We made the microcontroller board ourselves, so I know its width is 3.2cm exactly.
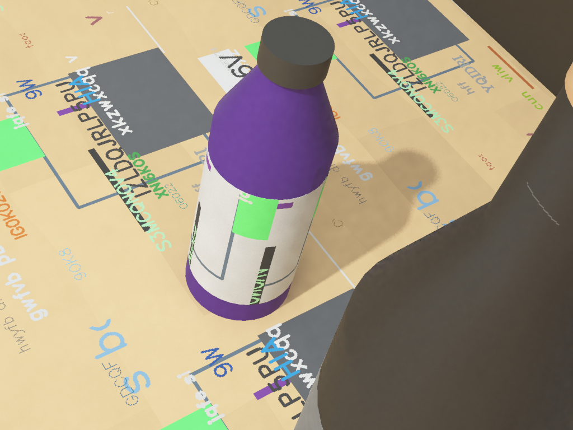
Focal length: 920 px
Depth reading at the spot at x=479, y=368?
about 22.8cm

